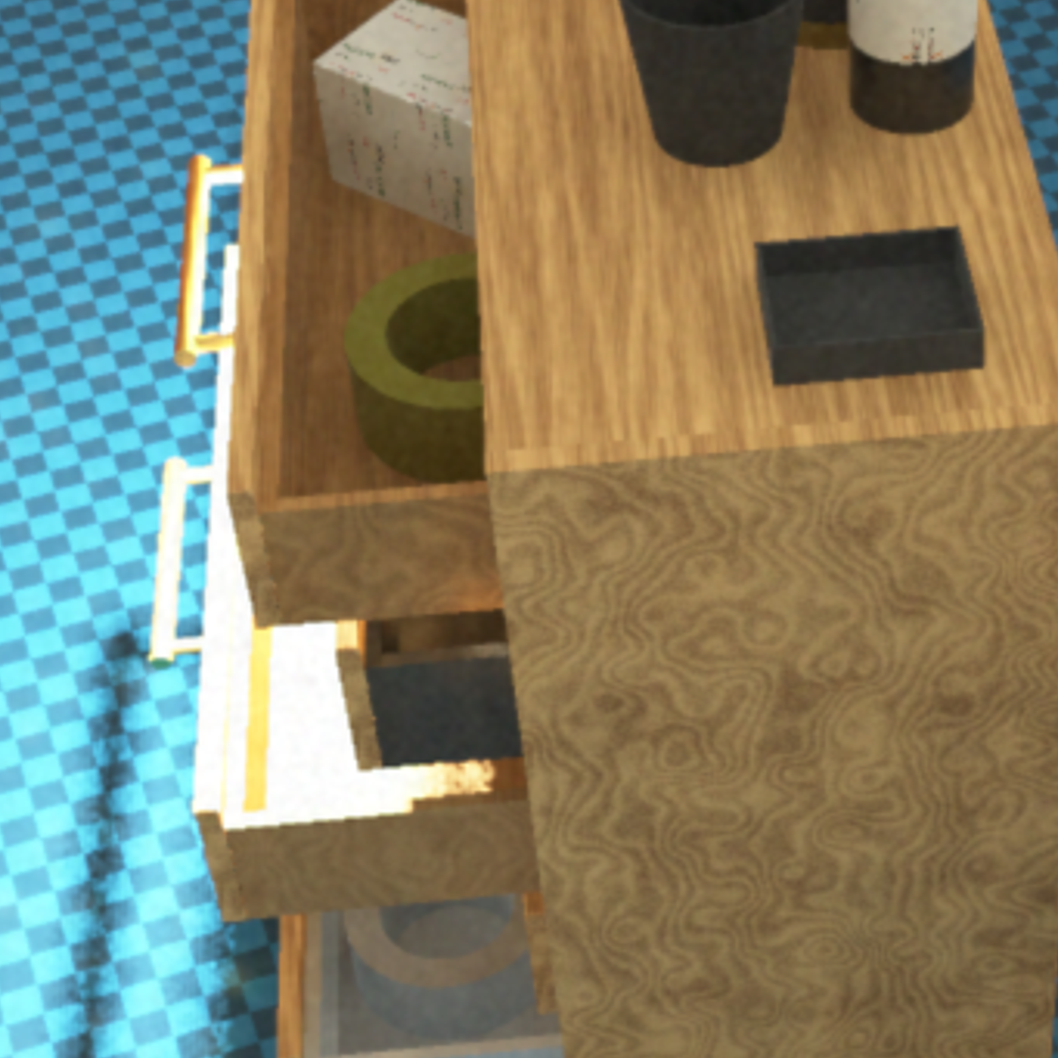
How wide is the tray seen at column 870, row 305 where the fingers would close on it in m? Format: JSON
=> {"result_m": 0.09}
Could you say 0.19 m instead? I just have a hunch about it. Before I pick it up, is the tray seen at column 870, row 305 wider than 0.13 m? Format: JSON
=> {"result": false}
